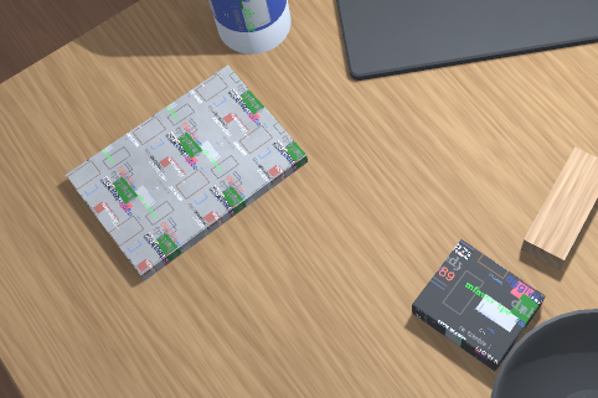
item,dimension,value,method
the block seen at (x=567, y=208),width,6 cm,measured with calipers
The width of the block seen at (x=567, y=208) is 6 cm.
